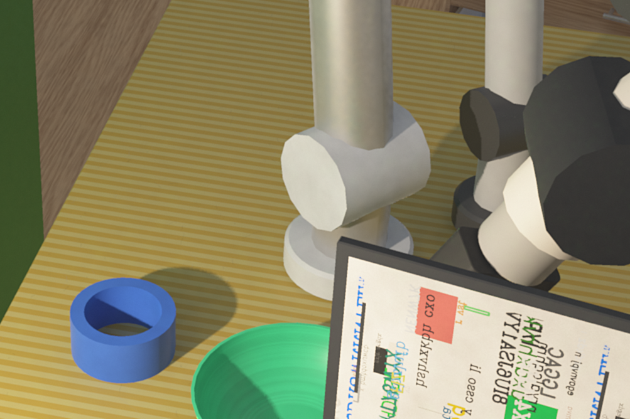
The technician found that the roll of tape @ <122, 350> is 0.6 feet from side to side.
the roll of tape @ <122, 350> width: 0.6 feet
